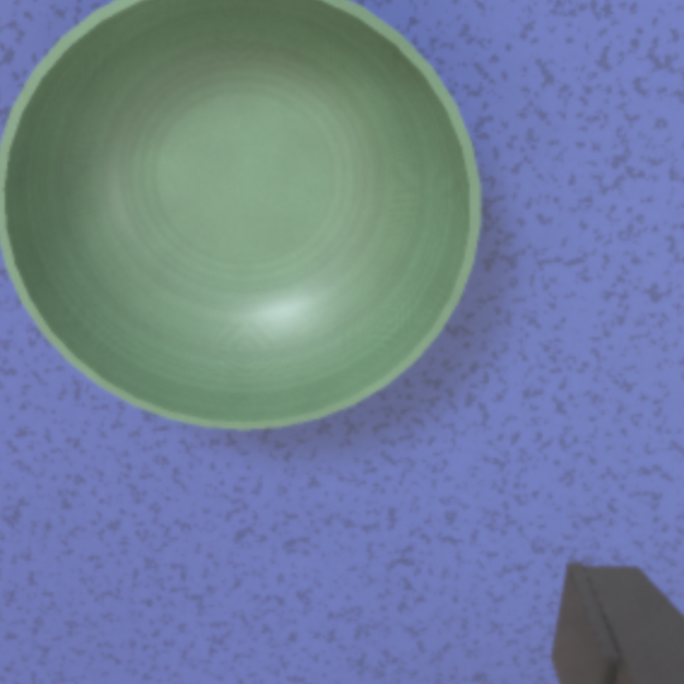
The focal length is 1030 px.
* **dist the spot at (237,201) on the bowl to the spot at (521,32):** 105 millimeters.
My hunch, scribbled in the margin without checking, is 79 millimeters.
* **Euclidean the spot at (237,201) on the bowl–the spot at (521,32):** 105 millimeters.
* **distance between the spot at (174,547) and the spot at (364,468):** 86 millimeters.
